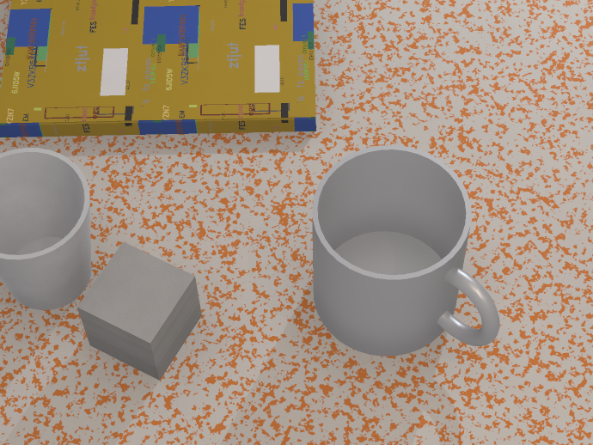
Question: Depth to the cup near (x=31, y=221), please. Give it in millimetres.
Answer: Around 821 mm.

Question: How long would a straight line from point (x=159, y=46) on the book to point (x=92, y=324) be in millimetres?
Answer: Around 224 mm.

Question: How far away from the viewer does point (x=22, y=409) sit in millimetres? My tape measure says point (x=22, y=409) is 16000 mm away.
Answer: Roughly 778 mm. The 16000 mm figure must have the wrong number or unit.

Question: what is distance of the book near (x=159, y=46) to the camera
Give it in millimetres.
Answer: Around 900 mm.

